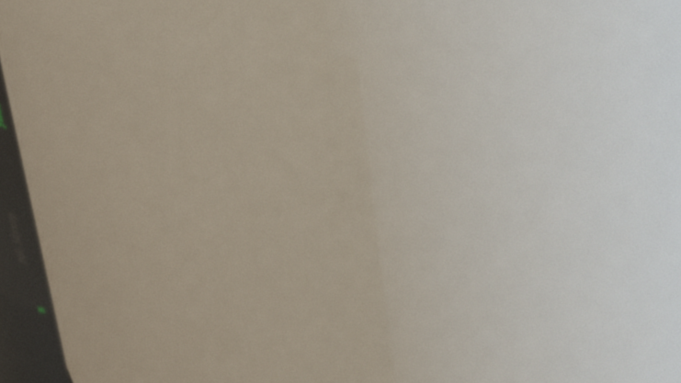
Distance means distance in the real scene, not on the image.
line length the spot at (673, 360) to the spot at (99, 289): 7.3 centimetres
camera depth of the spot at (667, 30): 37.8 centimetres
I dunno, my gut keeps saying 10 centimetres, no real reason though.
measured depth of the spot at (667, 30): 37.8 centimetres
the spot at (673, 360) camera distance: 41.3 centimetres
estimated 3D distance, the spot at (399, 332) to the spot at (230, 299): 2 centimetres
